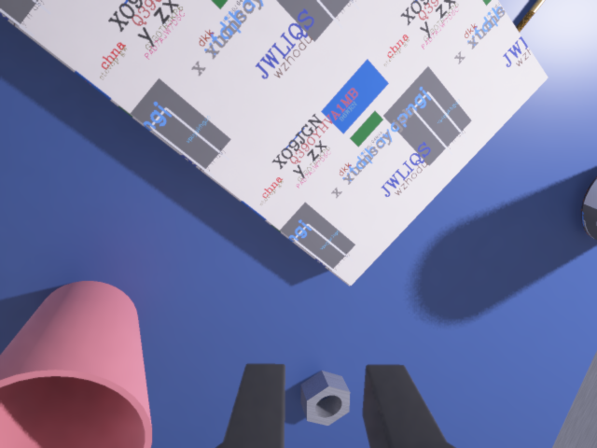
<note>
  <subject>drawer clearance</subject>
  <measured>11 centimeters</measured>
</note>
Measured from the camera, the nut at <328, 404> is 33.5 centimeters away.
